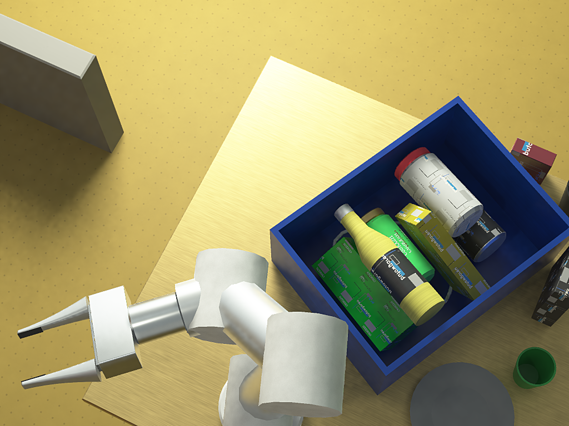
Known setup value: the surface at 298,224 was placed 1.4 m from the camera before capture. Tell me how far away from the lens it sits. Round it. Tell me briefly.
1.4 m.
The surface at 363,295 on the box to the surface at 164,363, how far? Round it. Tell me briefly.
0.3 m
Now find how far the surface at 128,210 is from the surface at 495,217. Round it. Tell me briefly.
0.8 m
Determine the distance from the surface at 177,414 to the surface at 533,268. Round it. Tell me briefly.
0.5 m
